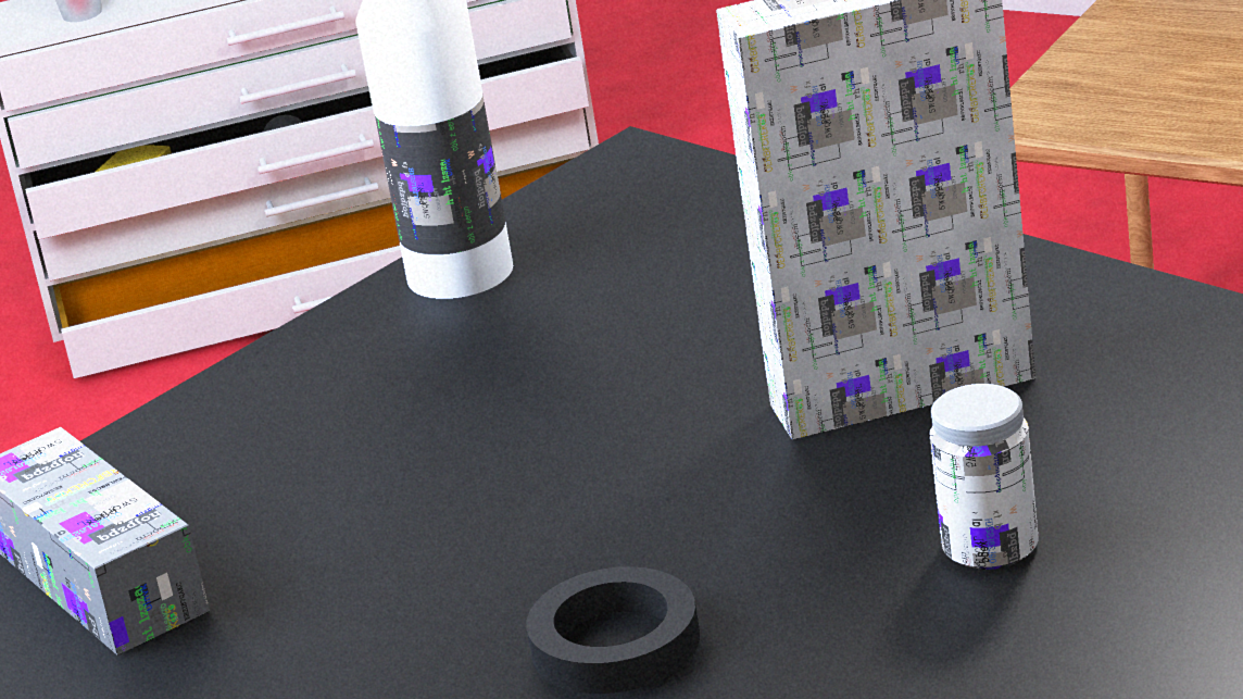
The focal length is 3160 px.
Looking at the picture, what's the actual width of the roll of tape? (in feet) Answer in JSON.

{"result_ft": 0.4}

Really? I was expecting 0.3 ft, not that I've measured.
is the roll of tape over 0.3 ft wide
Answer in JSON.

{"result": true}

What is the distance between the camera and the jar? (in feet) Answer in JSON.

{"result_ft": 6.7}

